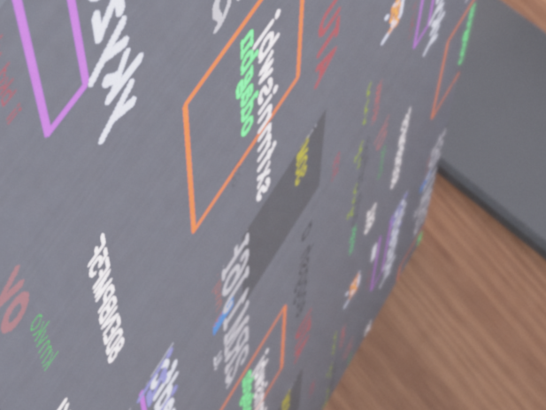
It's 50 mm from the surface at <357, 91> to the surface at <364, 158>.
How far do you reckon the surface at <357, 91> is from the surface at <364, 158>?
50 mm
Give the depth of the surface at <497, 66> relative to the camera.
629 mm
